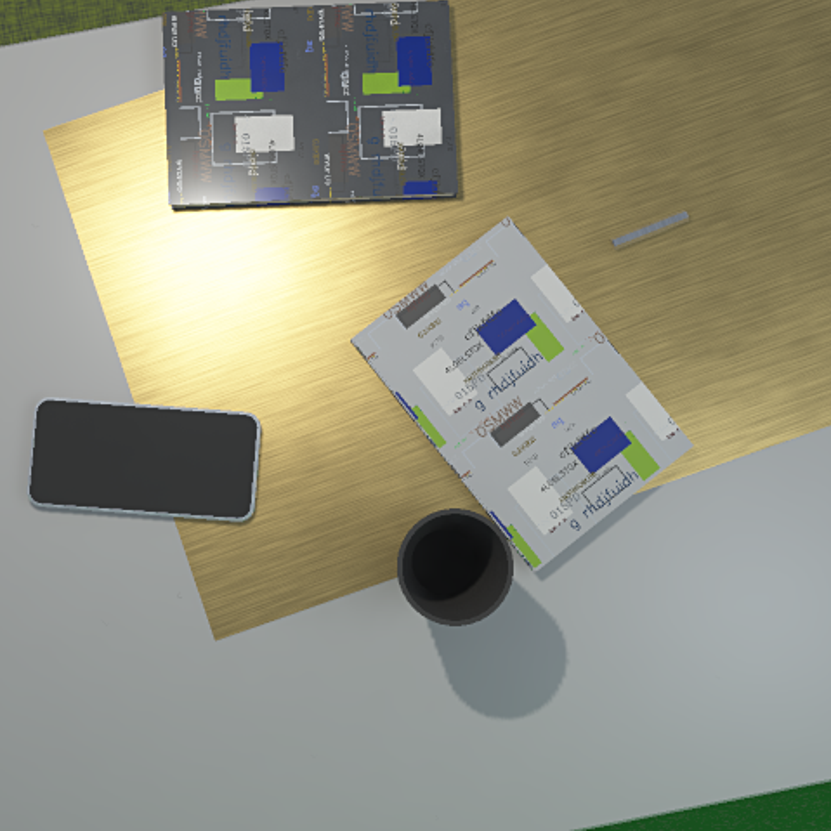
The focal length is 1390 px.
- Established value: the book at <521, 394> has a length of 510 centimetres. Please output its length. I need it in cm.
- I think there's been a mix-up: it looks like 18.8 centimetres, not 510 centimetres.
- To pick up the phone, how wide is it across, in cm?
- 6.9 centimetres
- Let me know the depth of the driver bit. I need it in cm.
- 90.3 centimetres
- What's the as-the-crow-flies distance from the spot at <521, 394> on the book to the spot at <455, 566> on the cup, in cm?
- 11.7 centimetres
